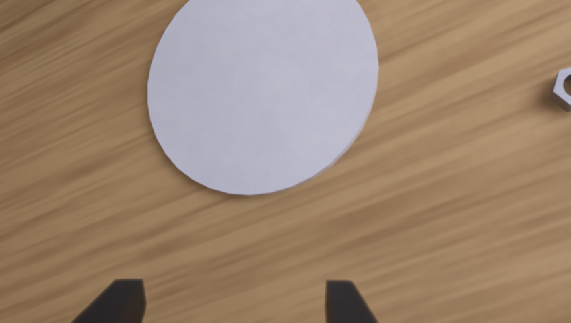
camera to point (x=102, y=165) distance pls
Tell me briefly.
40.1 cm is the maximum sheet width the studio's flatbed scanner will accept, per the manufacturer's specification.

That's 20.5 cm.

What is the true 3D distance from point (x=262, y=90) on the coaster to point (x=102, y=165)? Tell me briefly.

They're about 8 cm apart.

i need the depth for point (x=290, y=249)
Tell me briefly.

The depth is 17.4 cm.

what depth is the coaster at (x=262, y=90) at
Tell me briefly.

Its depth is about 18.6 cm.

